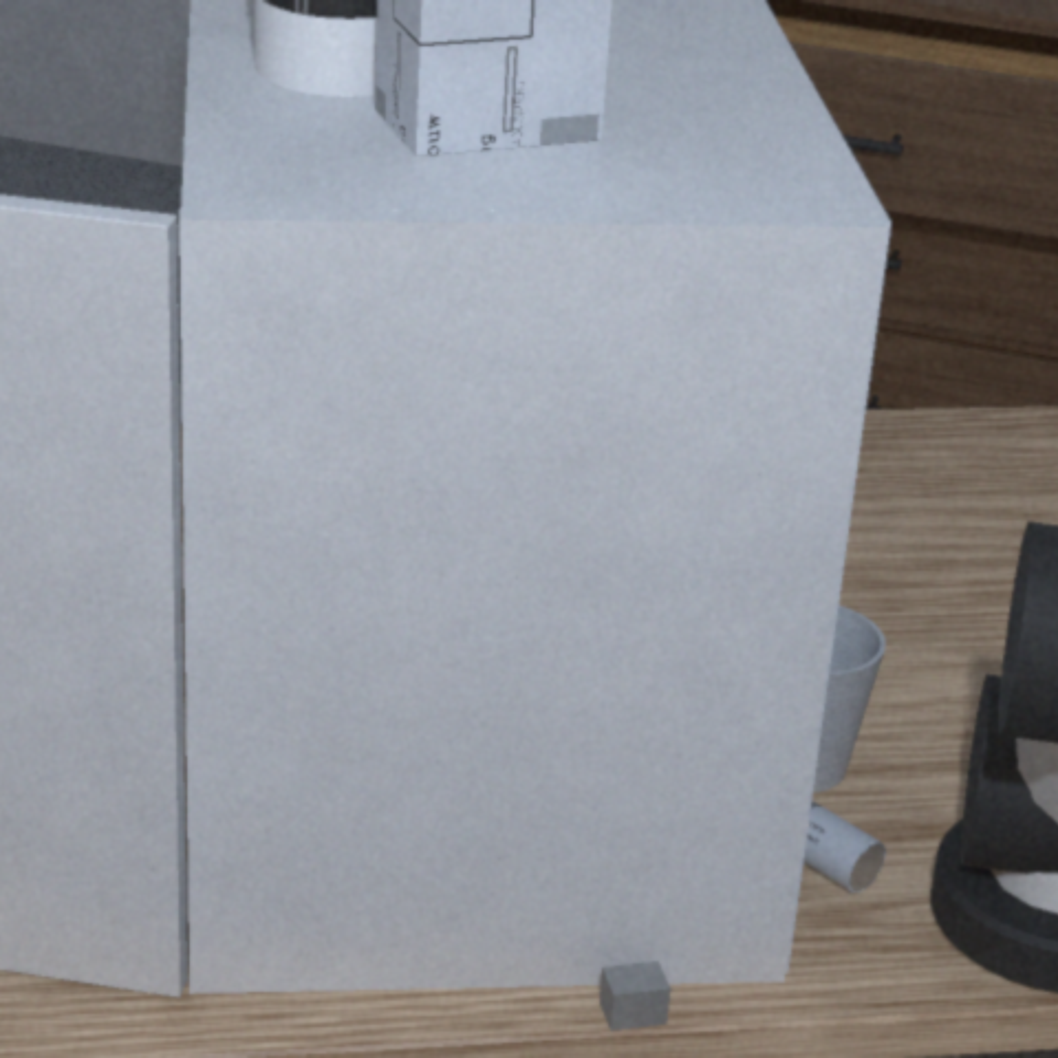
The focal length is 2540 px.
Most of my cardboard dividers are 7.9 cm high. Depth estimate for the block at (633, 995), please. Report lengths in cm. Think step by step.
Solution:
True size ≈ 3.7 cm
Edge pixels: (599, 999), (669, 991)
Apparent size = √((669 - 599)² + (999 - 991)²) = 70 px
Distance from the camera = focal length · true size / apparent size = 2540 · 3.7 / 70 = 134.3 cm
